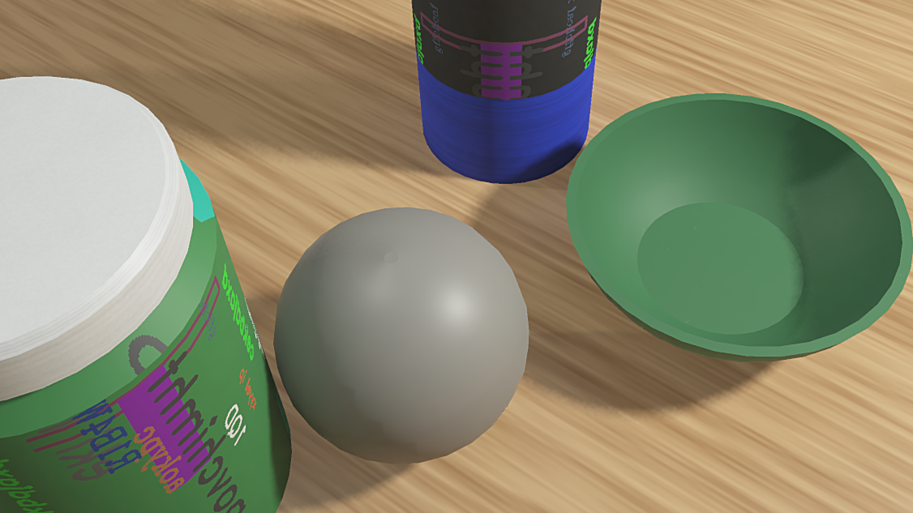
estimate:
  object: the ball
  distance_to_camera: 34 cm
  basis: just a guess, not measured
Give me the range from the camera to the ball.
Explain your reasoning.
Real size ≈ 6.3 cm
Opposite edges: (284, 384), (518, 287)
Size in pixels = sqrt((518 - 284)^2 + (384 - 287)^2) = 253 px
Focal length ≈ 980 px
Distance from the camera = focal length * real size / size in pixels = 980 * 6.3 / 253 = 24.4 cm
